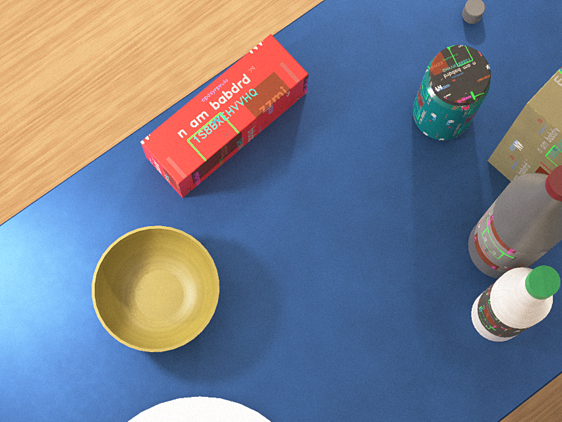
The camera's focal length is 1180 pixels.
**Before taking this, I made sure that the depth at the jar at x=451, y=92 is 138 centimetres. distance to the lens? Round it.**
138 centimetres.

